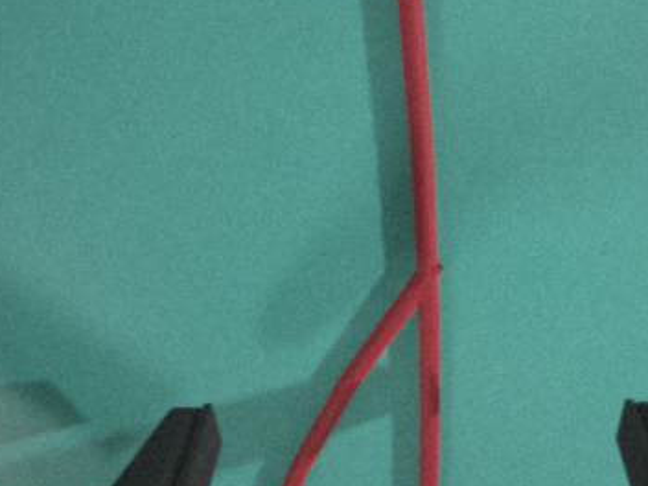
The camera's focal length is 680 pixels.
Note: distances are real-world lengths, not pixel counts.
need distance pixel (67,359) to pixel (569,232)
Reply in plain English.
I'd say 9.8 cm.
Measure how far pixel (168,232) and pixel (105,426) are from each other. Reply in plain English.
About 4.3 cm.
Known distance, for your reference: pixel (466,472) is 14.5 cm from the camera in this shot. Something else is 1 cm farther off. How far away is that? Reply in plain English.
It works out to 15.5 cm.
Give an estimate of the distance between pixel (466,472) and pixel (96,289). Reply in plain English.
8.4 cm
